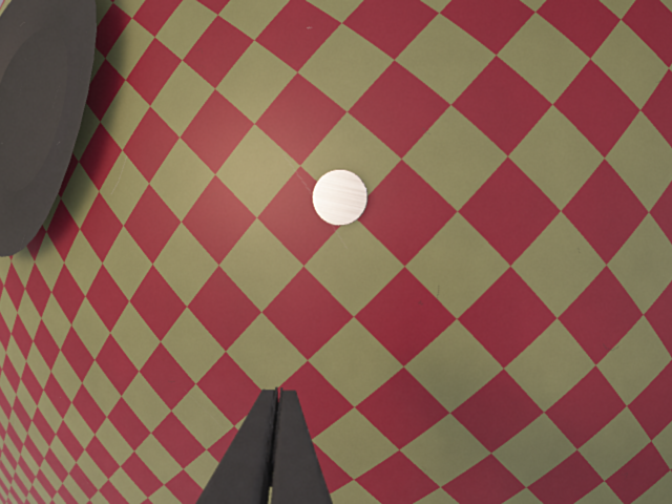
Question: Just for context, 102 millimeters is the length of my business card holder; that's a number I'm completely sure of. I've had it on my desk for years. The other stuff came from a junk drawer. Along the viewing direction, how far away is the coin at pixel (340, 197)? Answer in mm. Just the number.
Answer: 155

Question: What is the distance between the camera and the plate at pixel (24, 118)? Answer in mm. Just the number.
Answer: 210

